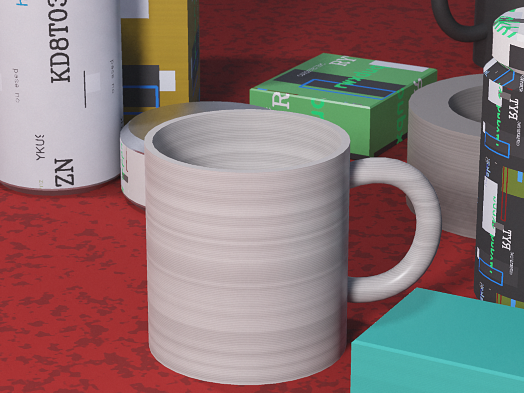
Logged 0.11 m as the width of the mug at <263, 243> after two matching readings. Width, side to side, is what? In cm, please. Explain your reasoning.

Physical span = 11.0 cm (as stated)
Answer: 11.0 cm
